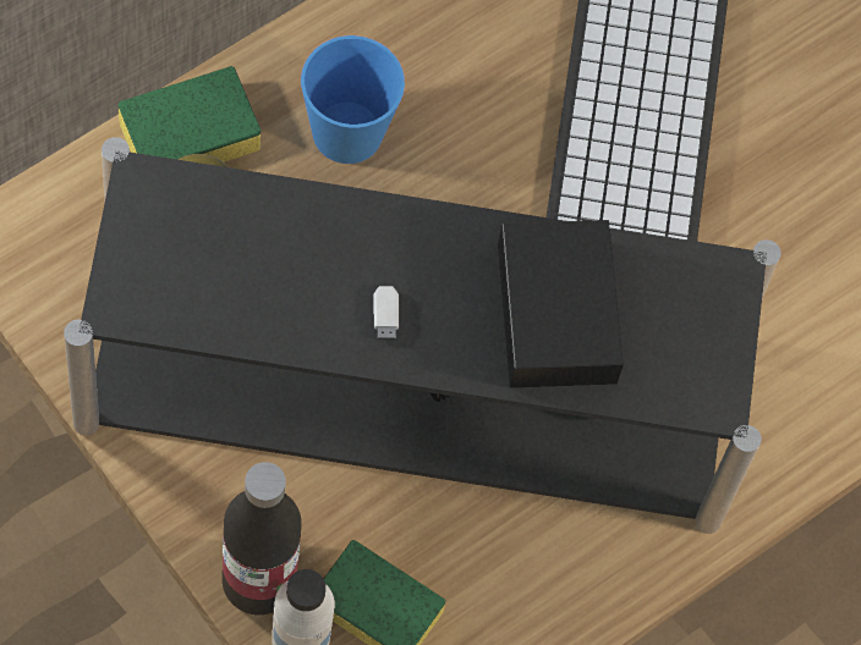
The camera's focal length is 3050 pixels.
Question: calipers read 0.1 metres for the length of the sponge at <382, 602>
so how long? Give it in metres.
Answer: The answer is 0.1 metres.

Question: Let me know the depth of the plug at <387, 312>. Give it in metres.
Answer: It's 2.5 metres away.

